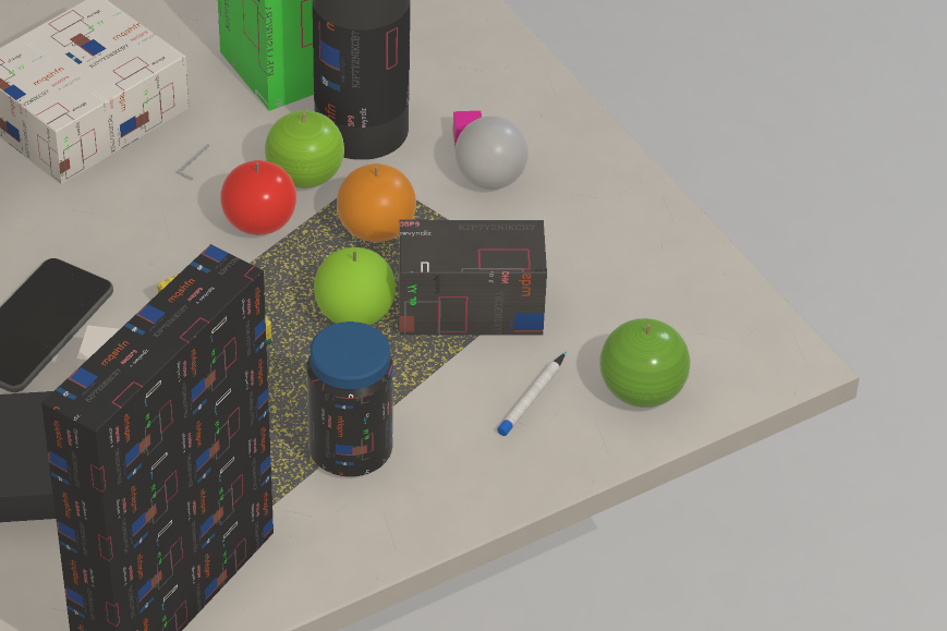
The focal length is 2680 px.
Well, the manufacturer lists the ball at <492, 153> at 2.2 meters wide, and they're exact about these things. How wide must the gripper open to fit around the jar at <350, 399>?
0.07 meters.
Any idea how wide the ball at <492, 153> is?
Roughly 0.06 meters. The 2.2 meters figure must have the wrong number or unit.
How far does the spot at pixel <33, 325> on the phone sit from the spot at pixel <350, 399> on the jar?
0.34 meters.
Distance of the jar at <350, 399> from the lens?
2.12 meters.
